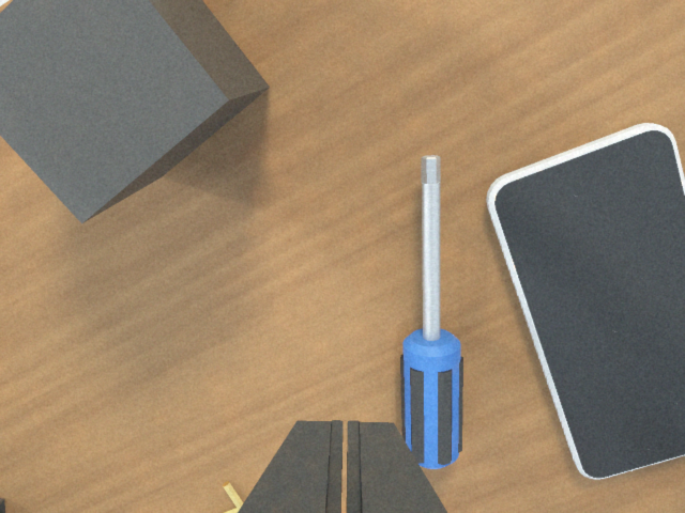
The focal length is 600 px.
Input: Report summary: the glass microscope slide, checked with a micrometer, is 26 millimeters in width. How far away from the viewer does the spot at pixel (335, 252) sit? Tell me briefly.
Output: Around 256 millimeters.
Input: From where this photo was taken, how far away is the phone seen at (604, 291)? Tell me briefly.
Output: 248 millimeters or so.
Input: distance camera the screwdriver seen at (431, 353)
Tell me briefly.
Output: Roughly 243 millimeters.
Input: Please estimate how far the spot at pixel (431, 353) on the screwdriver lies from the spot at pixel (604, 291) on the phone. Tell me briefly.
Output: approx 77 millimeters
